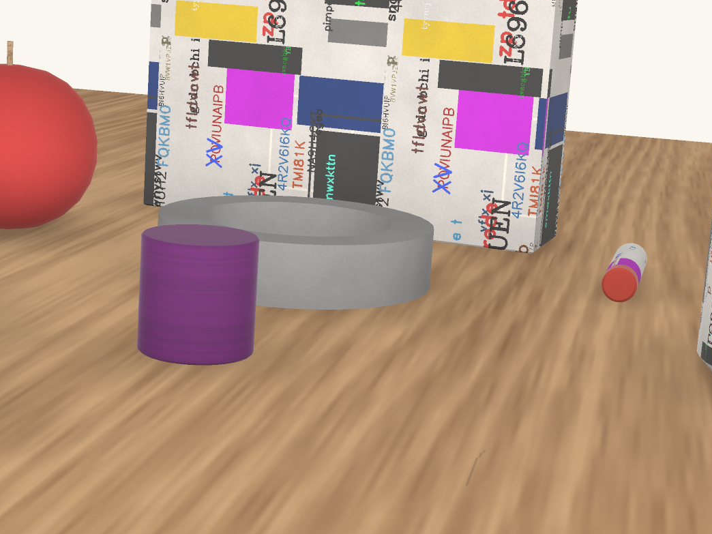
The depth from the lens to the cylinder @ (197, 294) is 46.6 cm.
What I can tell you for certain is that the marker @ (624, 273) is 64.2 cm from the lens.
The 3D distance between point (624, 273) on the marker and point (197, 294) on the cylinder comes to 21.8 cm.
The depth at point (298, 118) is 76.9 cm.
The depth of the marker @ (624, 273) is 64.2 cm.
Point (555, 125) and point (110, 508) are 43.2 cm apart.
